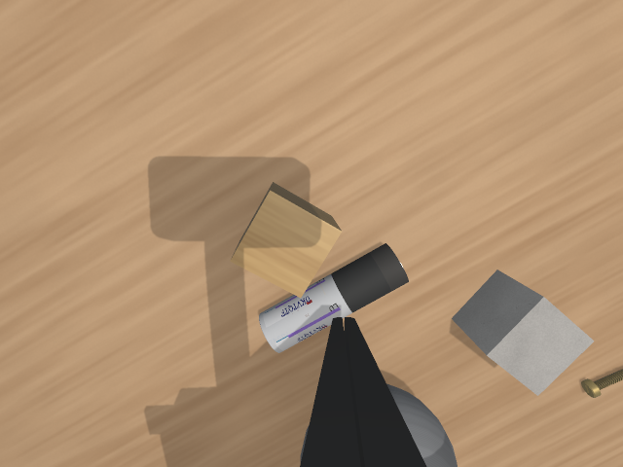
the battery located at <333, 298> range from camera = 163 mm
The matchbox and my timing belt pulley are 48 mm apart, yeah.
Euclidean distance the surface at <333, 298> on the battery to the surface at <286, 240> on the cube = 39 mm
